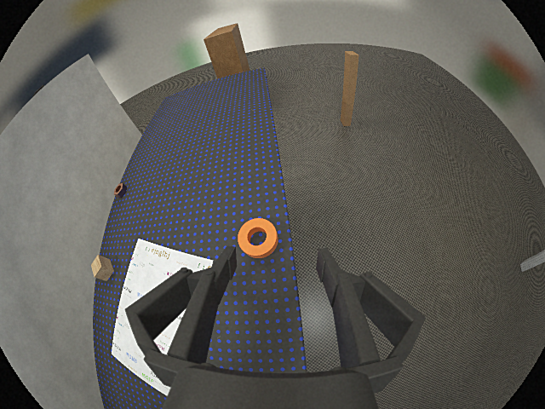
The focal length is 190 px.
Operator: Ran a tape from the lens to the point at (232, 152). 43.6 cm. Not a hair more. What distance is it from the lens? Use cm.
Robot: 43.6 cm.
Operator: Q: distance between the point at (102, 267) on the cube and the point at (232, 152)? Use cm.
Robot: Approximately 41.8 cm.
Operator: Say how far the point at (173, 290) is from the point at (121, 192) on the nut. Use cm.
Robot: Approximately 52.3 cm.
